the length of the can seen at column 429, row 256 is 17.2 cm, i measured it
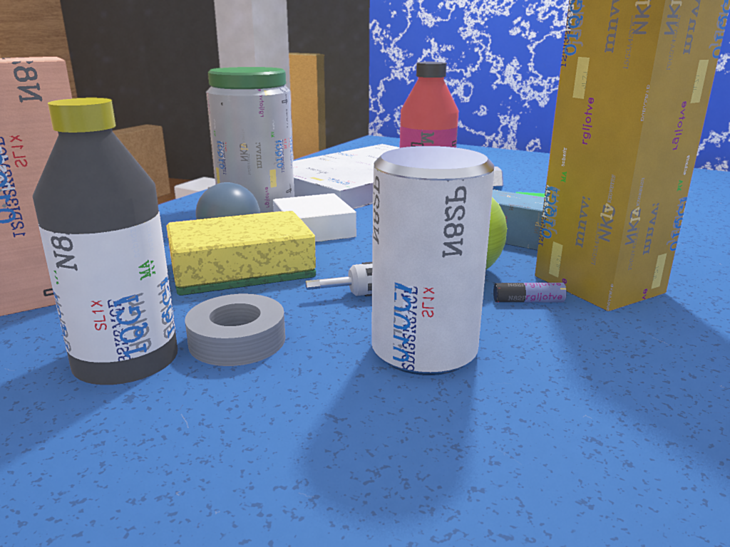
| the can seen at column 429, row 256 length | 17.2 cm |
